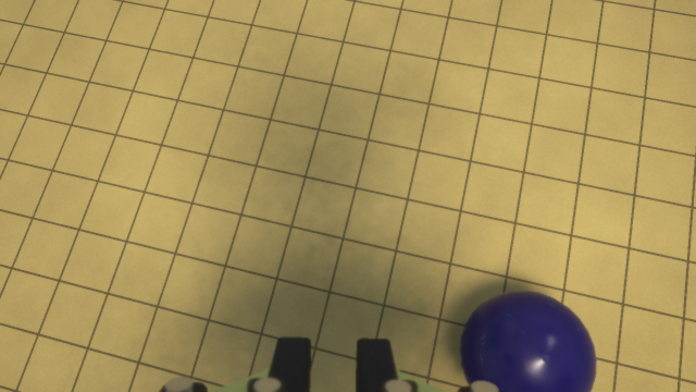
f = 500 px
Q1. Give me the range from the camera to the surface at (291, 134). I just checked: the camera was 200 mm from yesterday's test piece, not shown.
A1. approximately 216 mm

